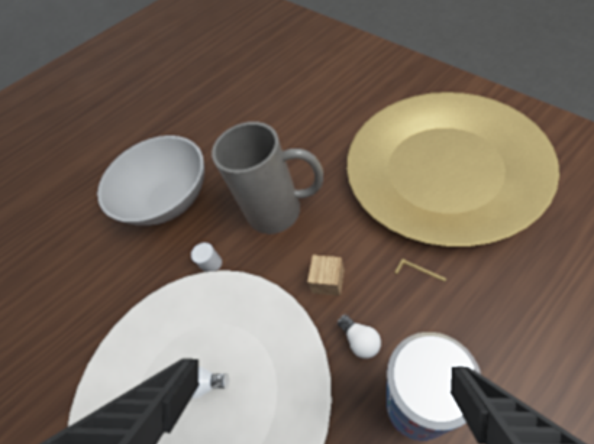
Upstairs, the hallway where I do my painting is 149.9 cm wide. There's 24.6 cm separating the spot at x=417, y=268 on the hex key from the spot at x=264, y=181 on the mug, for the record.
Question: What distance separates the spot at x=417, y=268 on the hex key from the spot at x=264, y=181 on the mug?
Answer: 24.6 cm

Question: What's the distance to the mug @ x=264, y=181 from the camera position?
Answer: 50.3 cm

